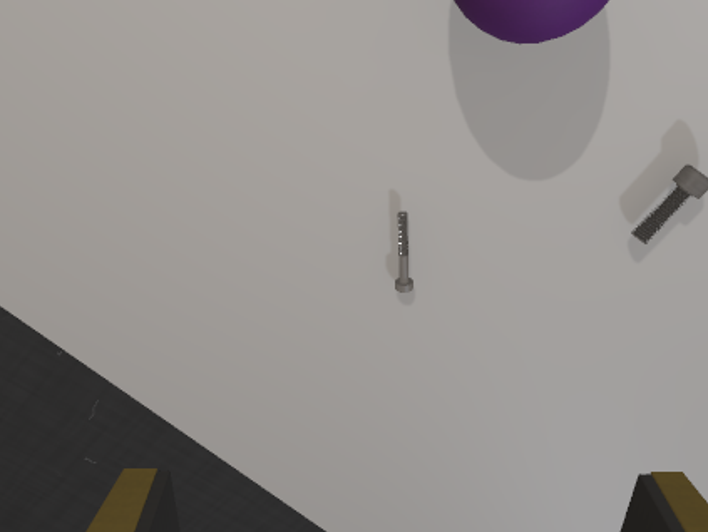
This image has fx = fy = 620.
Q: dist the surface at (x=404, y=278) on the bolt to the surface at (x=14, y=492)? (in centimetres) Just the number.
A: 17.6
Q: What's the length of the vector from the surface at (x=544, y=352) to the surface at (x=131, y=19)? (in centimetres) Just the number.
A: 16.2
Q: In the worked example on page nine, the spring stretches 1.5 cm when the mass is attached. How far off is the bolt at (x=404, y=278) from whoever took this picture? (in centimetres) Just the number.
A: 19.1
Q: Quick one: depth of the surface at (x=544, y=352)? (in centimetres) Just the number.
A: 21.1
